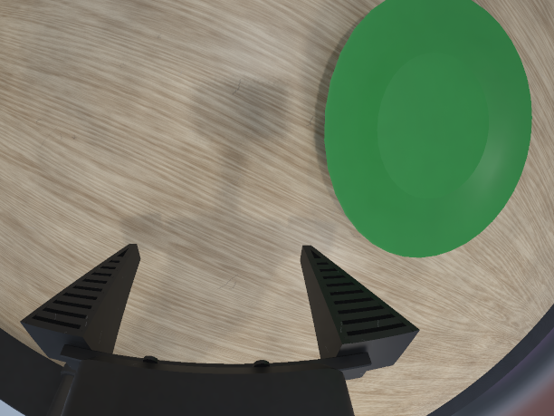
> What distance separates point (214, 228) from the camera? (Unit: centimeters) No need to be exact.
The depth is 19 centimeters.
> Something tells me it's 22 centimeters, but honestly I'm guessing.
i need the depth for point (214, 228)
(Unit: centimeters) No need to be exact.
Somewhere near 19 centimeters.
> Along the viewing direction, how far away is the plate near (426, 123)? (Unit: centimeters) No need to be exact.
That's 16 centimeters.
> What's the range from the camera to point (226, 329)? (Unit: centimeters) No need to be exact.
Depth: 24 centimeters.
